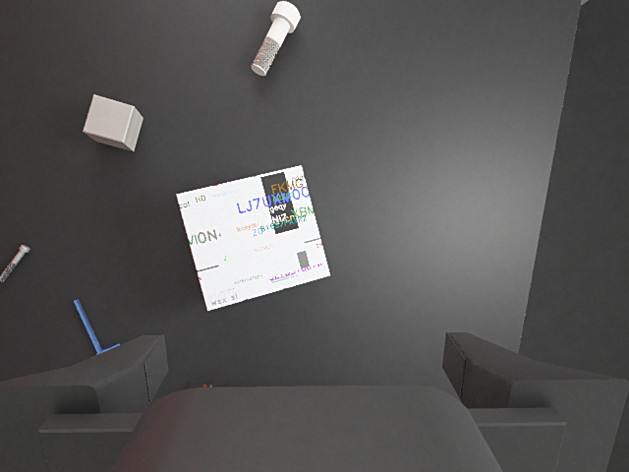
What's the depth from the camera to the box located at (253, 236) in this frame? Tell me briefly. It's about 15.3 inches away.
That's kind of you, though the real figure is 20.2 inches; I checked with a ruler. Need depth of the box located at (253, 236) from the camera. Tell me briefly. That's 20.2 inches.
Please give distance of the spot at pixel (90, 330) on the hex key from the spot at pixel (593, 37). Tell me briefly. It comes to 108.8 inches.
